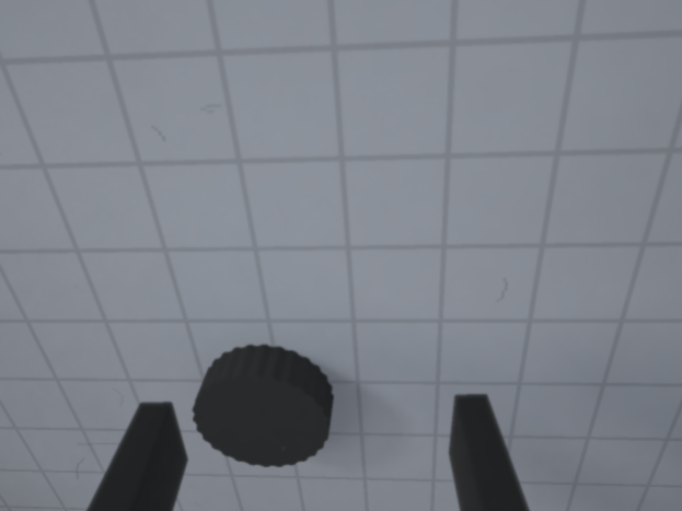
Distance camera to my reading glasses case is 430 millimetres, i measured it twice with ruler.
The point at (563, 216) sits 145 millimetres from the camera.
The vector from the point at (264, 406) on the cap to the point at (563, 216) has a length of 108 millimetres.
